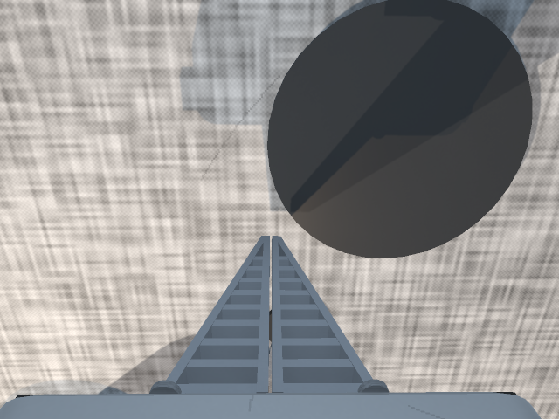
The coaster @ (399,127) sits 12.7 centimetres from the camera.
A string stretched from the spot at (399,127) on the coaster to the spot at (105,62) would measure 9.9 centimetres.
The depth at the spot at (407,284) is 15.8 centimetres.
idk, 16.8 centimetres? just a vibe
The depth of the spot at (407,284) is 15.8 centimetres.
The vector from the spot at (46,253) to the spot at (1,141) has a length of 4.5 centimetres.
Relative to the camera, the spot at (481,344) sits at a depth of 17.3 centimetres.
